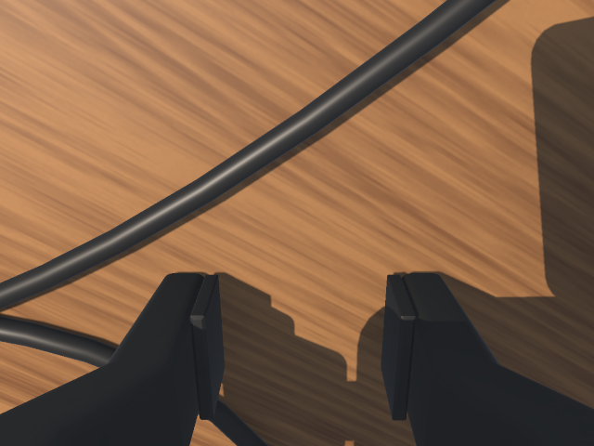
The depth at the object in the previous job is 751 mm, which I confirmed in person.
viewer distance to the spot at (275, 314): 99 mm.
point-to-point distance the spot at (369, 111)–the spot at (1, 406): 96 mm.
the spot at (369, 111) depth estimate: 84 mm.
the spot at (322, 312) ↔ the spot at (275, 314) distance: 9 mm.
